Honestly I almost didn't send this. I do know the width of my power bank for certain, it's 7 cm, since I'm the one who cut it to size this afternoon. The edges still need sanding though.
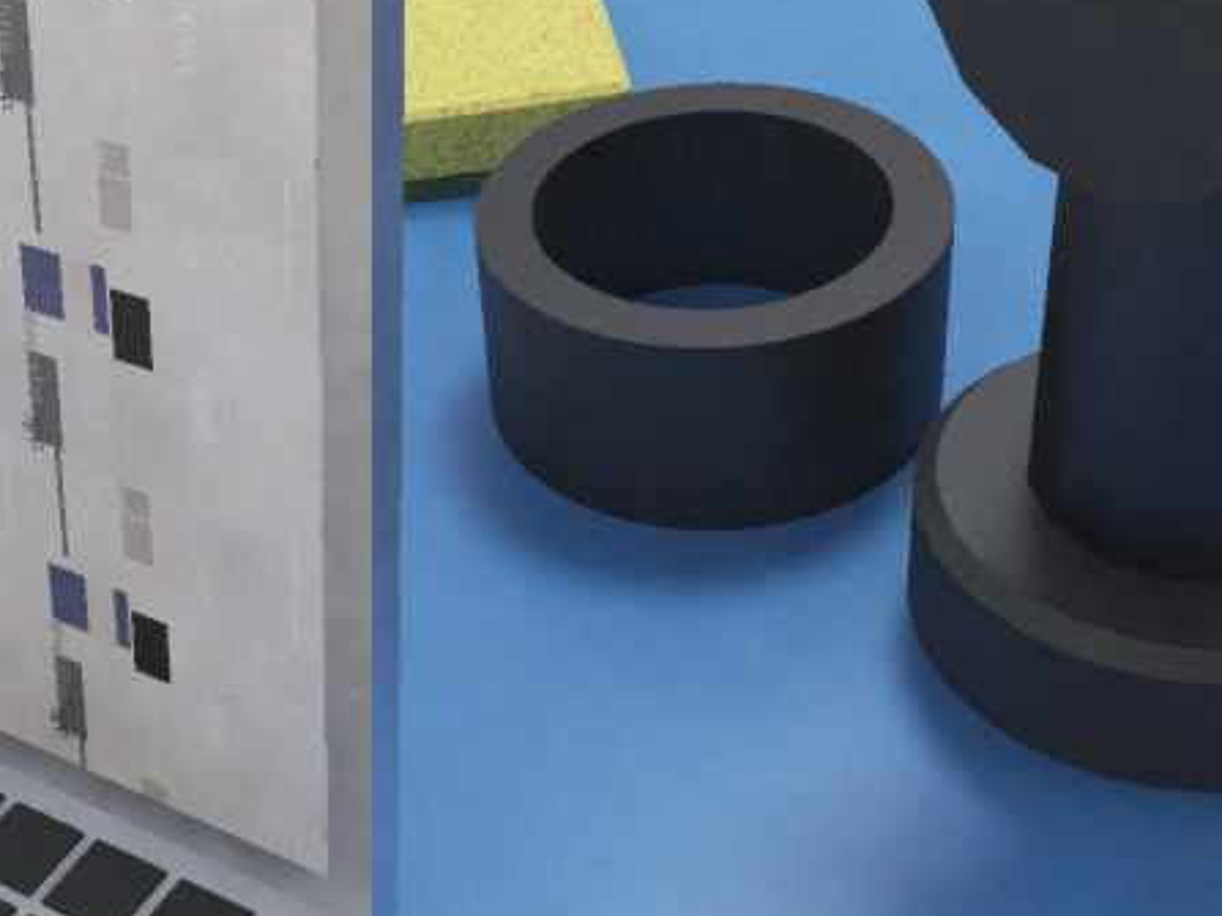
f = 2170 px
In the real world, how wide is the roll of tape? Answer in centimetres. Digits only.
9.5
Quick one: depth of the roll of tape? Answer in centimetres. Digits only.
42.8
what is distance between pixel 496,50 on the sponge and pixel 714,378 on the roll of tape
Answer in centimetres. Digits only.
16.7
